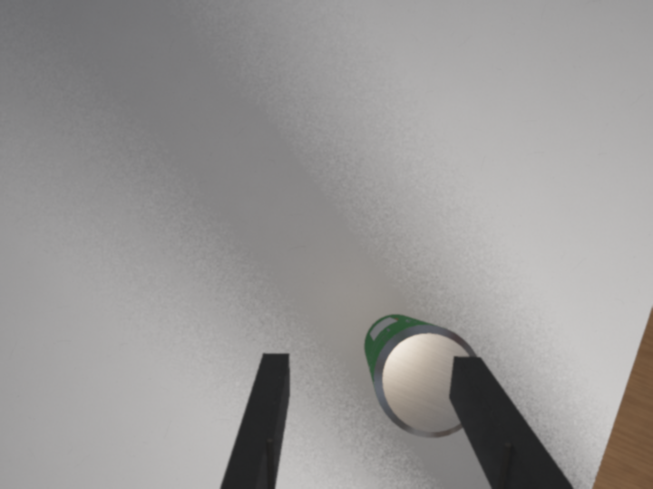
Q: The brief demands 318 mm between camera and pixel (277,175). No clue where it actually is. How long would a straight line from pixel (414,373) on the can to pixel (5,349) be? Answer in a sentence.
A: A straight line from pixel (414,373) on the can to pixel (5,349) would be 361 mm long.
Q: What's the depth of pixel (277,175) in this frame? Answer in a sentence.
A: The depth of pixel (277,175) is 338 mm.
